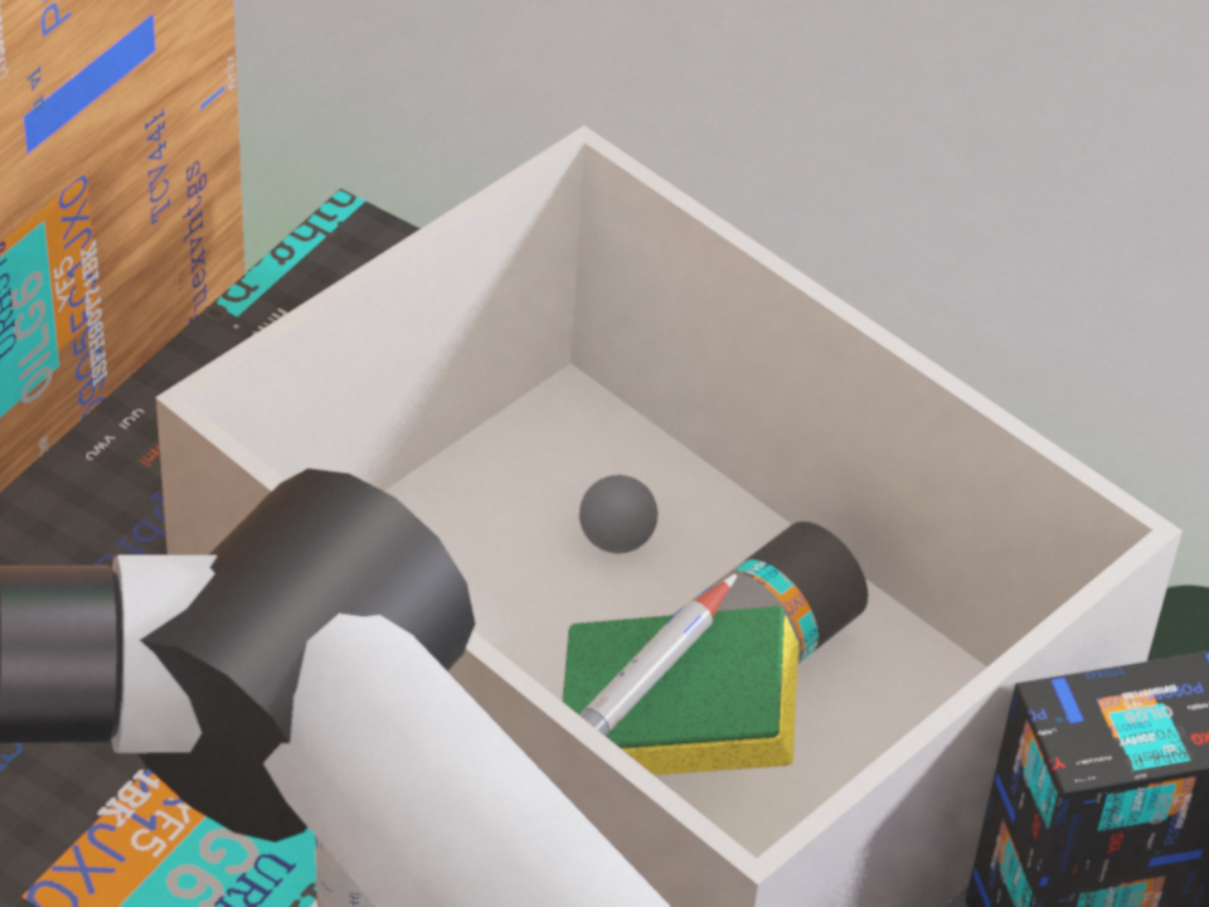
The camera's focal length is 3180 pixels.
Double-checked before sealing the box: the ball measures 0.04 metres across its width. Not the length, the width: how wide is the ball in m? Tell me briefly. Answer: Using the given value, 0.04 metres.
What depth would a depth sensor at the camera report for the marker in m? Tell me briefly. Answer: 1.46 metres from the camera.
